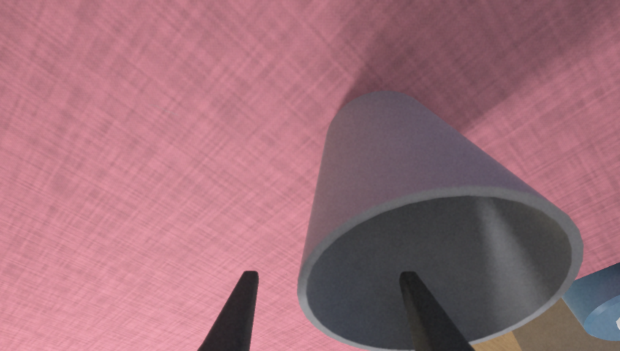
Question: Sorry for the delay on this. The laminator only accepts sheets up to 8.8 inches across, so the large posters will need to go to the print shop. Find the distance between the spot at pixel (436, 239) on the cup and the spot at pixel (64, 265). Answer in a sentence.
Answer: The straight-line distance between the spot at pixel (436, 239) on the cup and the spot at pixel (64, 265) is 11.1 inches.

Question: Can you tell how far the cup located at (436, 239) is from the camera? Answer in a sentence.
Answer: The z-distance from the camera to the cup located at (436, 239) is 6 inches.

